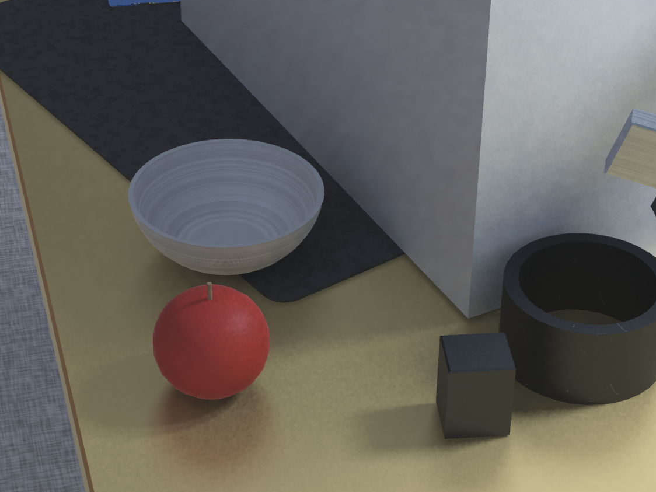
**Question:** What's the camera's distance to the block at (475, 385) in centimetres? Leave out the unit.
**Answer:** 90.2

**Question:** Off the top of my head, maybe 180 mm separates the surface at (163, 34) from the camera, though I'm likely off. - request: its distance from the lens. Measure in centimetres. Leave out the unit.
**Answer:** 127.3

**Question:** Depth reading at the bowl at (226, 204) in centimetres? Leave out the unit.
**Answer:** 108

